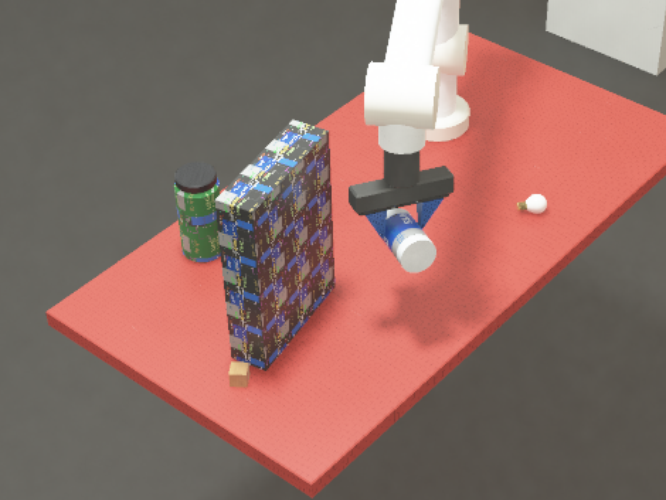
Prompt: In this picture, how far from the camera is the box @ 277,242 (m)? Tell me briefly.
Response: Around 2 m.

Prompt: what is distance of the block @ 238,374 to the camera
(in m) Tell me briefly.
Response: 2 m.

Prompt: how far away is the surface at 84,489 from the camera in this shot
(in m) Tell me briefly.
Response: I'd estimate 3 m.

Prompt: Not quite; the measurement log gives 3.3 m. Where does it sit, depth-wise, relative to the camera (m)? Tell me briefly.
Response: 3.3 m from the camera.

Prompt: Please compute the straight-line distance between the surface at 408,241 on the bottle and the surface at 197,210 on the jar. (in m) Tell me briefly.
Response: I get 0.4 m.

